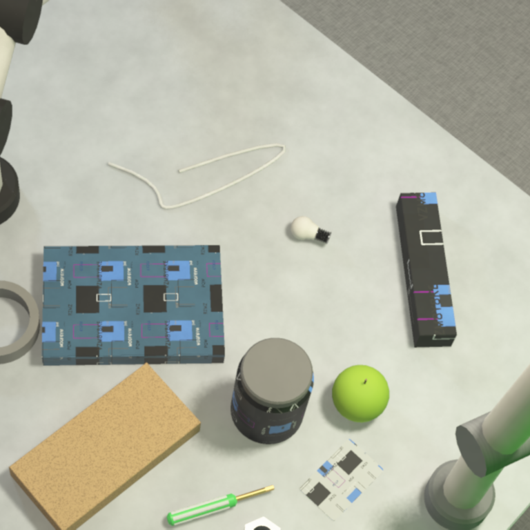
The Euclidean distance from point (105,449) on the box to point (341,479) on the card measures 0.27 metres.
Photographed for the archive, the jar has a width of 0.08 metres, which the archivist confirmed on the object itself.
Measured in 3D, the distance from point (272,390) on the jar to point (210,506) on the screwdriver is 0.15 metres.
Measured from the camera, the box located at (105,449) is 1.53 metres away.
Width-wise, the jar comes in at 0.08 metres.
